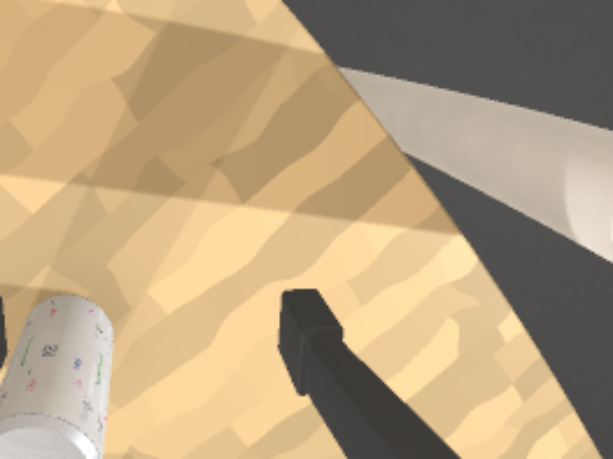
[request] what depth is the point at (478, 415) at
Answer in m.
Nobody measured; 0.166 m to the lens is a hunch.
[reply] 0.455 m
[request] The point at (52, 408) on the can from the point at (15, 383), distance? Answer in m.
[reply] 0.032 m
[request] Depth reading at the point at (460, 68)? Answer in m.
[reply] 1.352 m
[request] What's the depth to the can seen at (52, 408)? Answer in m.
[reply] 0.244 m
